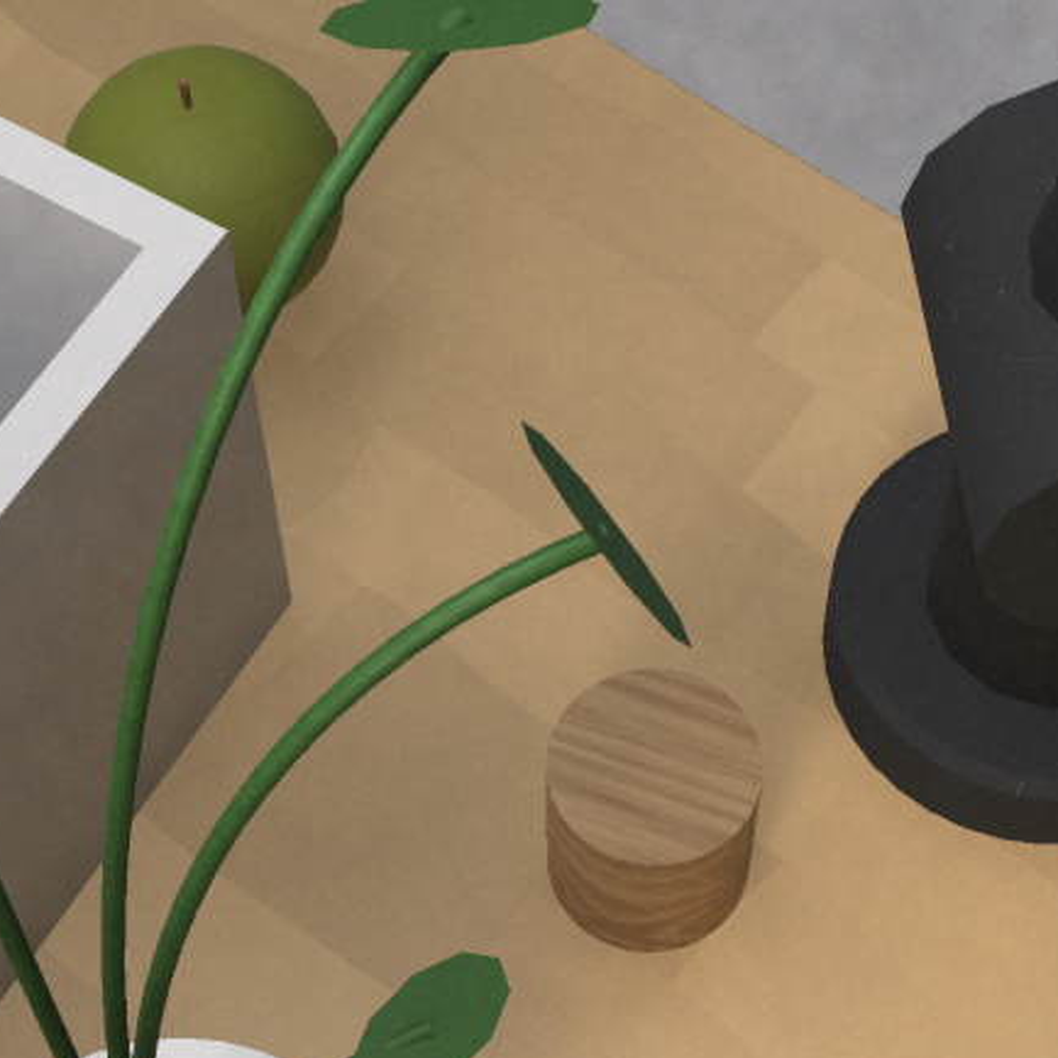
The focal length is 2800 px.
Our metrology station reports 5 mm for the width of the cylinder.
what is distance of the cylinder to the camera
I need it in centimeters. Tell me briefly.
Estimated at 67.2 cm.
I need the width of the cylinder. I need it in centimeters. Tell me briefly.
About 5 cm, going by the photo. Is 5 mm a typo?
